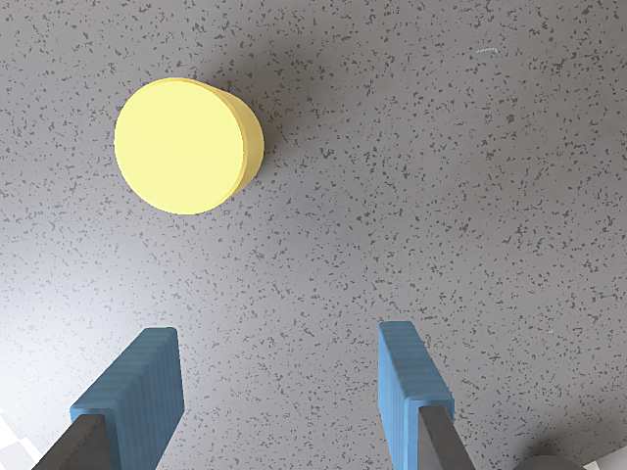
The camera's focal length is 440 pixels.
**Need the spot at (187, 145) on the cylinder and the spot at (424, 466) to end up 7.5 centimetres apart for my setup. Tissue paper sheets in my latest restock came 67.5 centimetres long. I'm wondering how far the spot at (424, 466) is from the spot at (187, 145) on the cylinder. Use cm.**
roughly 8.4 centimetres

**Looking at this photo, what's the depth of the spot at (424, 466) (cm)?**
roughly 6.6 centimetres

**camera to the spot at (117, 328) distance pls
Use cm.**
roughly 15.2 centimetres

